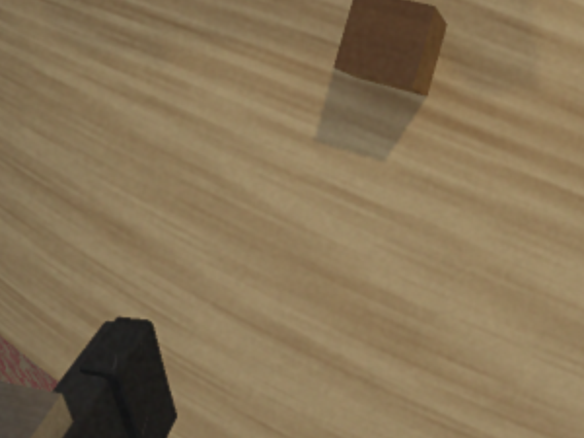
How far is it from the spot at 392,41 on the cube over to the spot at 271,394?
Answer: Estimated: 149 millimeters.
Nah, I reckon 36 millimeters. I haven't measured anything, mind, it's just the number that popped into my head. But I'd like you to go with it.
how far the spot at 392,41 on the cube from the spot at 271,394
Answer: Somewhere around 149 millimeters.
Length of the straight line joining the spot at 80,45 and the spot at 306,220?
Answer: 141 millimeters
